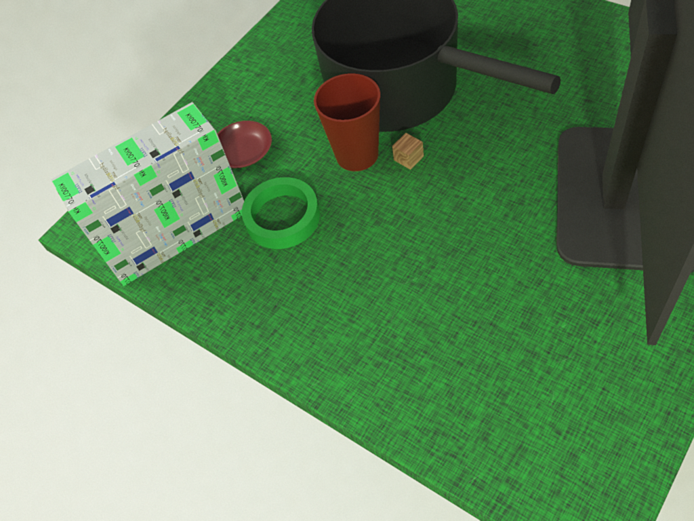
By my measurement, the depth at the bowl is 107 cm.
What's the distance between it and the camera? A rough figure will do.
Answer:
107 cm.
